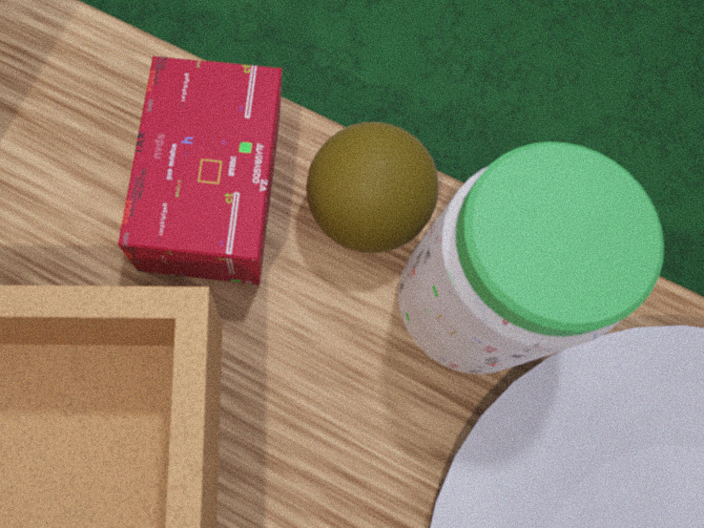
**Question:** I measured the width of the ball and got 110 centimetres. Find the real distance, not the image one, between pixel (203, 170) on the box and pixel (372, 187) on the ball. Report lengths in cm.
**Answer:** 6.9 centimetres

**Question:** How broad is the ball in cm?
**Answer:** It looks closer to 5.4 centimetres, so I'd double-check that 110 centimetres.

